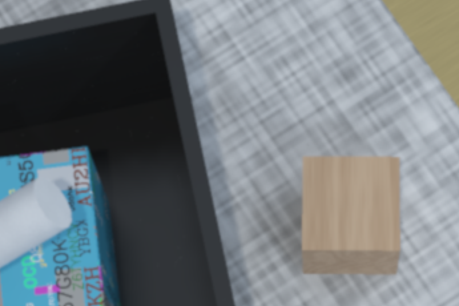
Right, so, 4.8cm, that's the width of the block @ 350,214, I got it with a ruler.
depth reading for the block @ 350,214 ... 93.7cm
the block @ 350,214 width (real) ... 4.8cm
